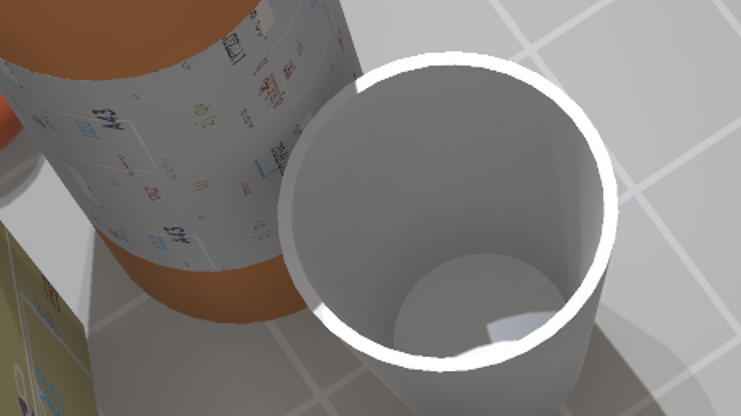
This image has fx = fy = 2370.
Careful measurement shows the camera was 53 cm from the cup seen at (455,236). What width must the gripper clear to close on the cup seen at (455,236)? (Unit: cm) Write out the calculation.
Depth ≈ 53.0 cm (given)
Edge pixels: (333, 97), (586, 350)
Size in the image = √((586 - 333)² + (350 - 97)²) = 358 px
Physical size = depth · size in the image / focal length = 53.0 · 358 / 2370 = 8.0 cm
